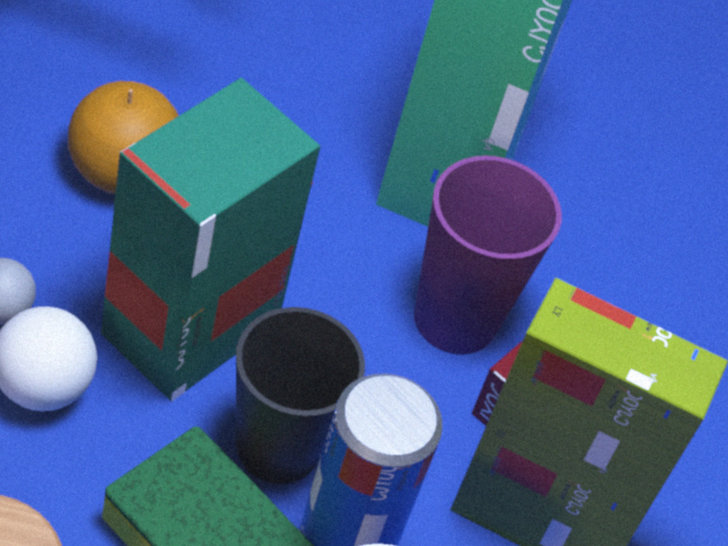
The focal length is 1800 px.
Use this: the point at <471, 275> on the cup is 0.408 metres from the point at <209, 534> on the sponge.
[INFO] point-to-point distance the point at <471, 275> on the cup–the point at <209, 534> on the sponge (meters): 0.408
